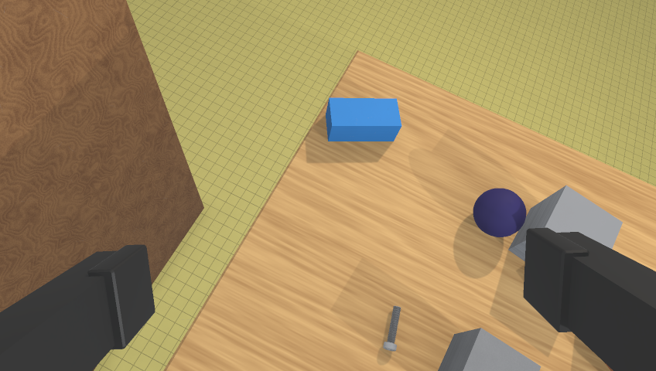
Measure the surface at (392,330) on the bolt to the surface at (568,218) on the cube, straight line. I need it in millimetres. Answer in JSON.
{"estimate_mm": 155}

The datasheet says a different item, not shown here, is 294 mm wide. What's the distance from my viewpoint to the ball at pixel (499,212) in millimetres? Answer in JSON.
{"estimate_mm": 315}

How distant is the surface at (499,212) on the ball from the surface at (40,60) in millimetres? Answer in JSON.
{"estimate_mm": 498}

